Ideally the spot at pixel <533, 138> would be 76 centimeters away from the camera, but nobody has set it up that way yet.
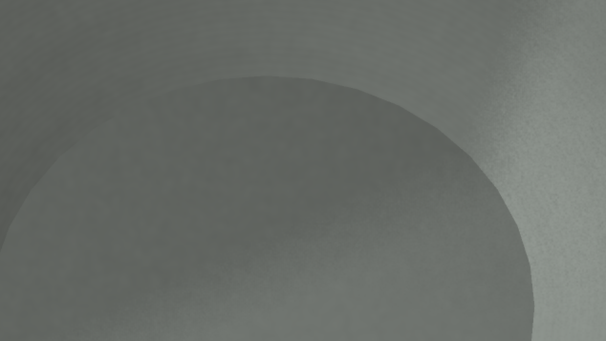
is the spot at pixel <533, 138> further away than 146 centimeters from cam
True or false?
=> False.
